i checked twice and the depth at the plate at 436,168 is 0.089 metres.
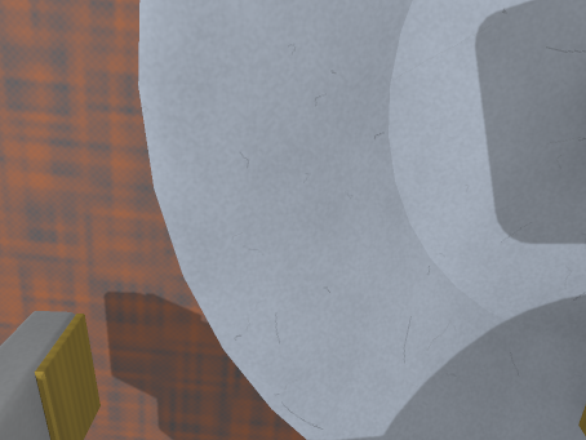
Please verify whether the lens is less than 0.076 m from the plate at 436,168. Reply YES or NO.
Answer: NO
